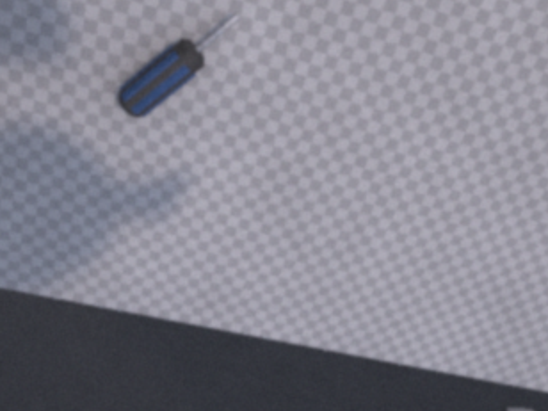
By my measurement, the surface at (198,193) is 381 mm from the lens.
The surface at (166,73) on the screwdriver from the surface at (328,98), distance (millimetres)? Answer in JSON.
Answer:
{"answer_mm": 105}
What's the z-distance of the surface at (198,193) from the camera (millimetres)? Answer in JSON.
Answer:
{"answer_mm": 381}
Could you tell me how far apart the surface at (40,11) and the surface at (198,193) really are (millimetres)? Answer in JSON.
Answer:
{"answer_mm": 147}
